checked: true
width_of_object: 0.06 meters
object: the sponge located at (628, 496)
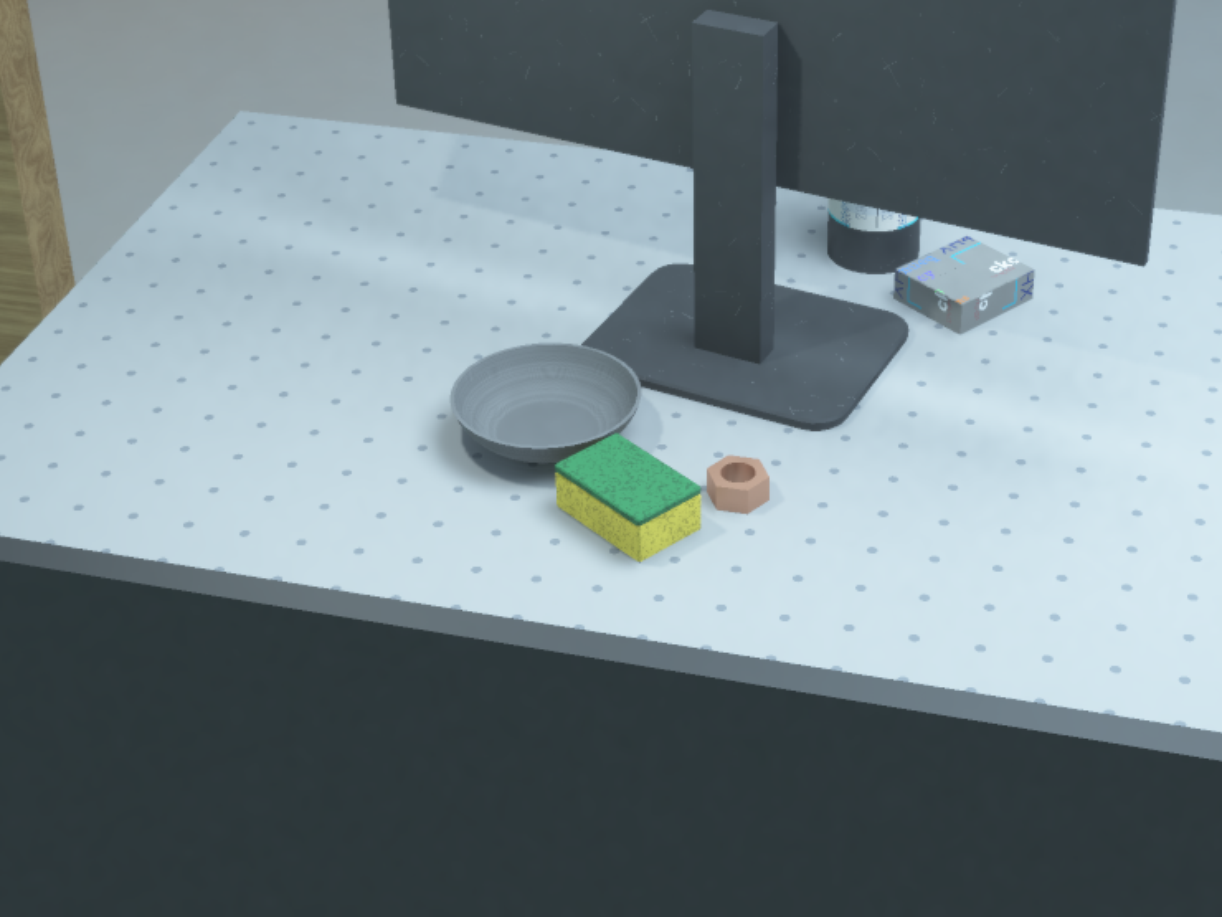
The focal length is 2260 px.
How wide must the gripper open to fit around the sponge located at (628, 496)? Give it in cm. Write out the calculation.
Actual span ≈ 6.0 cm (given)
No estimate is needed, so the answer is 6.0 cm.
